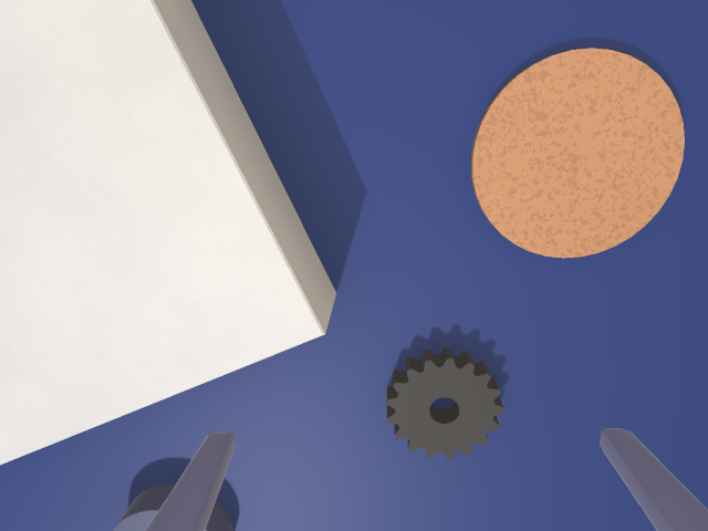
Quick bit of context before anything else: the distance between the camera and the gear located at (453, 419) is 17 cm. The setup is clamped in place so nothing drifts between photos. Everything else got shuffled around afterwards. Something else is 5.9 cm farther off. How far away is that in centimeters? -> 22.9 cm.
